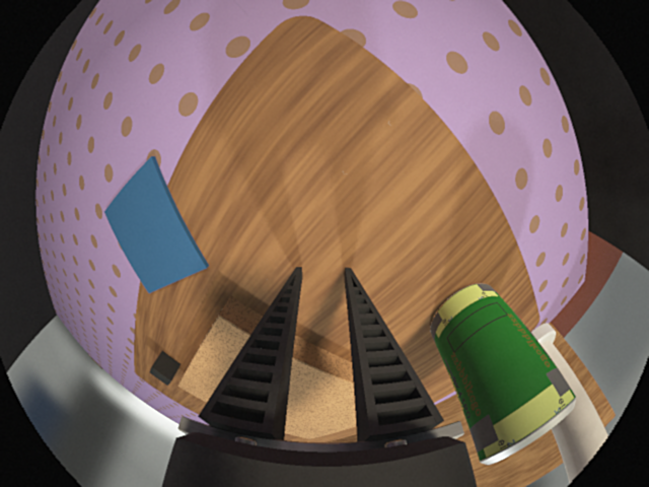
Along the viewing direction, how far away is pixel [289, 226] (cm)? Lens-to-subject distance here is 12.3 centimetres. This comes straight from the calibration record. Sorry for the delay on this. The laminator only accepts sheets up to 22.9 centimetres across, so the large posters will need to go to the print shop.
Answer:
That's 12.3 centimetres.
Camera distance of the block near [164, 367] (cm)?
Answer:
17.8 centimetres.
